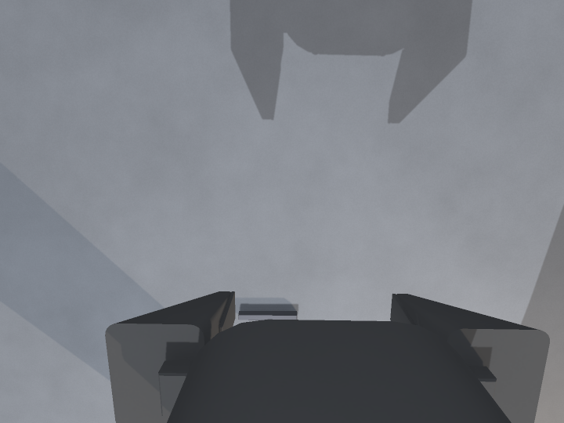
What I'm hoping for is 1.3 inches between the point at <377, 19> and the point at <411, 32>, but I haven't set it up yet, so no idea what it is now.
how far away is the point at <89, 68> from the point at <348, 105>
From the point at <348, 105> to the point at <89, 68> it is 6 inches.
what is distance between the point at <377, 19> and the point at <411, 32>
Measured in 3D, the distance from the point at <377, 19> to the point at <411, 32> is 0.8 inches.
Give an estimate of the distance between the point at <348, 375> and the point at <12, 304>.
The point at <348, 375> and the point at <12, 304> are 10.5 inches apart.
